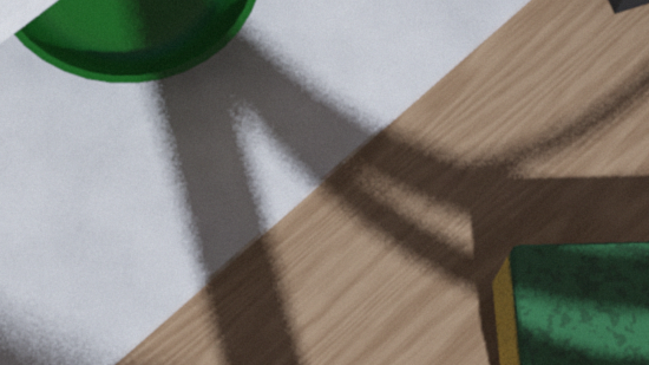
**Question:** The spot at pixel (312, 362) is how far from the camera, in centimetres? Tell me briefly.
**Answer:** Estimated at 52.9 cm.

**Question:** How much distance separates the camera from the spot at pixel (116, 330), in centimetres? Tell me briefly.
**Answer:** It's roughly 52.2 cm from the lens.

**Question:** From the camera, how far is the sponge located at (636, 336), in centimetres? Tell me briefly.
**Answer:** 49.9 cm.

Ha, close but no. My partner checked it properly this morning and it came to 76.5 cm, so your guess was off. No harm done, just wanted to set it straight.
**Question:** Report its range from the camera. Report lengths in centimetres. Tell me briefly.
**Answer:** 76.5 cm, as you mentioned.

